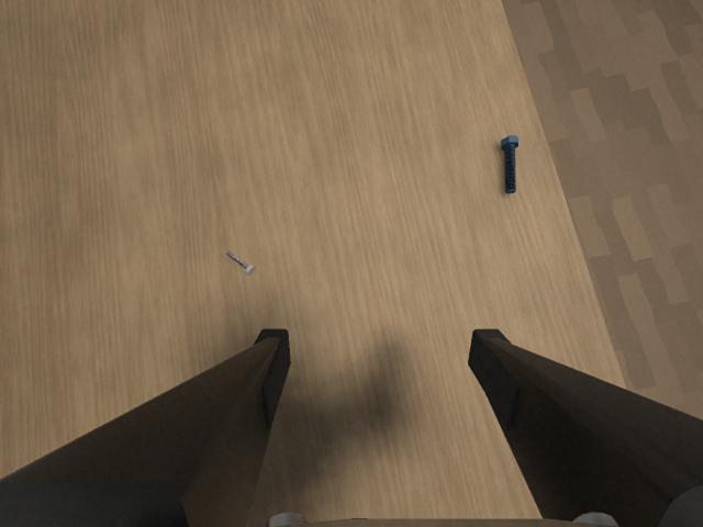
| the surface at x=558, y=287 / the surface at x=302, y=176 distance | 17.6 cm. |
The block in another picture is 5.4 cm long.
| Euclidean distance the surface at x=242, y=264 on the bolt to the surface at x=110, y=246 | 9.9 cm. |
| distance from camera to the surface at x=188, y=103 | 20.7 cm. |
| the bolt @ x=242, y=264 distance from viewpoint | 18.3 cm. |
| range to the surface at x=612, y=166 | 80.8 cm. |
